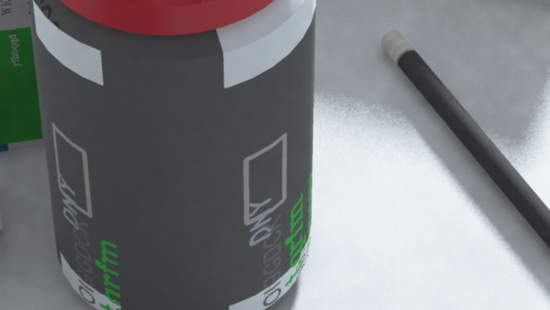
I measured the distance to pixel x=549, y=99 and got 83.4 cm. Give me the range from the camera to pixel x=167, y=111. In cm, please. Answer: 66.5 cm
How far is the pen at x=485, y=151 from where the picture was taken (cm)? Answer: 80.2 cm
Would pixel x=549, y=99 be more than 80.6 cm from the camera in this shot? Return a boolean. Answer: True
